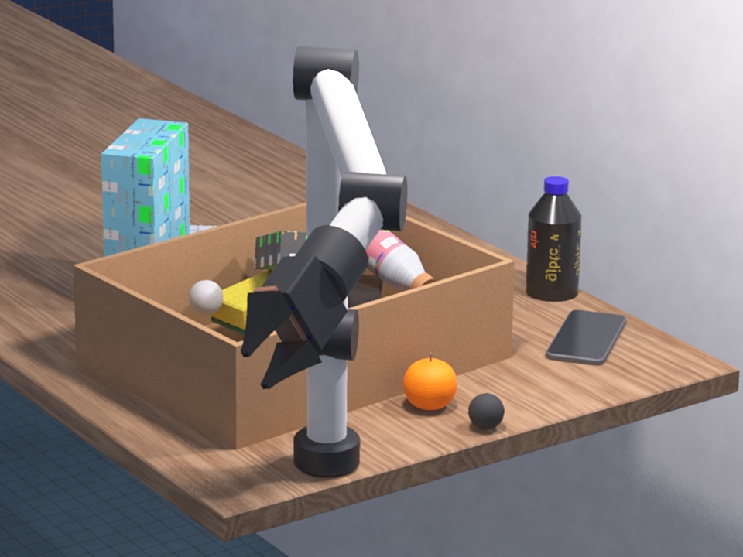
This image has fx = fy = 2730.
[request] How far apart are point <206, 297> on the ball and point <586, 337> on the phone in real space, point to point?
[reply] 0.45m
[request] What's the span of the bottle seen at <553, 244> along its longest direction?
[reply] 0.15m
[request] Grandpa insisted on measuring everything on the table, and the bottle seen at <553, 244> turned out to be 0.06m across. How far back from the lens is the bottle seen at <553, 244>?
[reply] 3.05m
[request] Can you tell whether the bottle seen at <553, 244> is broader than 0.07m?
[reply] nope
